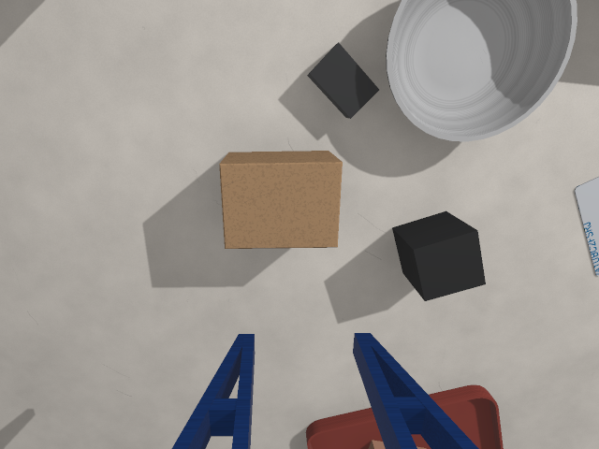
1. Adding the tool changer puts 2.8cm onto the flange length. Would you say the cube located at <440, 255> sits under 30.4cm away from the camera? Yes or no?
yes
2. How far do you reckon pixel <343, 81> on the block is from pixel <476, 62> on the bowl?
9.1cm
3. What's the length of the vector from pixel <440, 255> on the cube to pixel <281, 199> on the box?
11.6cm
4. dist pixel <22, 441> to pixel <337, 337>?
34cm
